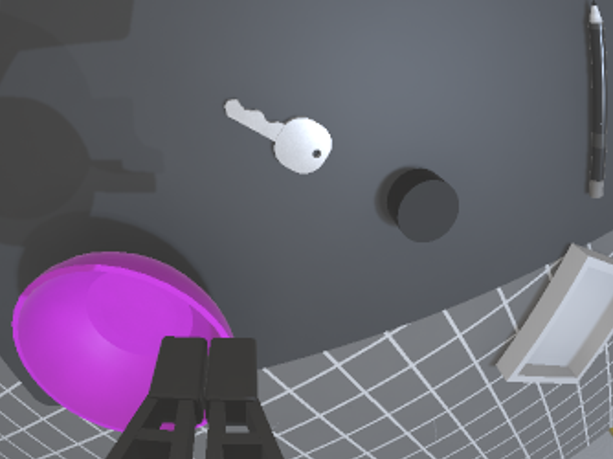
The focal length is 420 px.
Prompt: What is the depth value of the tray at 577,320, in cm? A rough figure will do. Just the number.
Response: 26

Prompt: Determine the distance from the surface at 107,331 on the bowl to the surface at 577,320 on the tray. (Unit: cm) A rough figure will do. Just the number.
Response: 31

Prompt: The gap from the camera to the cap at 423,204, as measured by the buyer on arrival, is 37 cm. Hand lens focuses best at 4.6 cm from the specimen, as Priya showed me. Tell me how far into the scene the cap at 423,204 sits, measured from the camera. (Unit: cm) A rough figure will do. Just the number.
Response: 37

